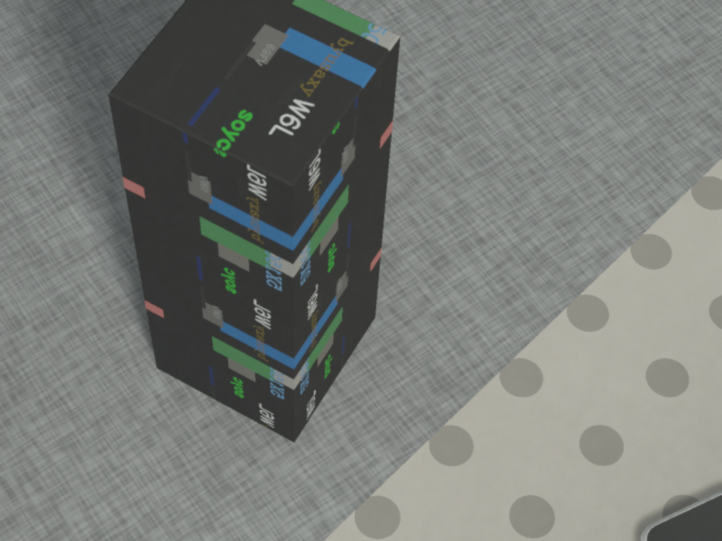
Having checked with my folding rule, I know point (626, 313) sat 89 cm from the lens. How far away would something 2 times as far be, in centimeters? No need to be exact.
178 cm
